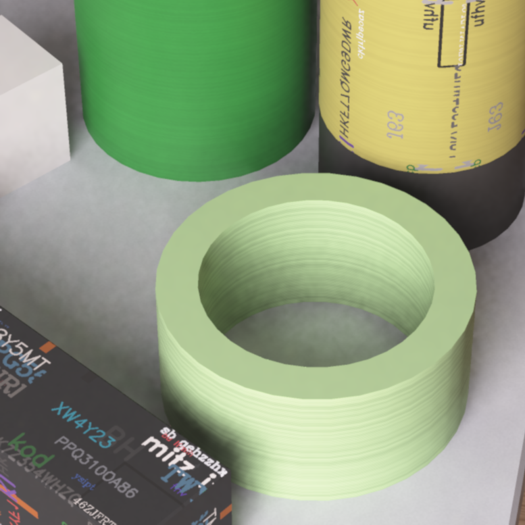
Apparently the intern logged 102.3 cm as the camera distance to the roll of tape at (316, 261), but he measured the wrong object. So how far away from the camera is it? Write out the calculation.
True size ≈ 10.0 cm
Opposite edges: (158, 336), (472, 336)
Apparent size = 472 - 158 = 314 px
Focal length ≈ 2340 px
Distance = focal length × true size / apparent size = 2340 × 10.0 / 314 = 74.5 cm
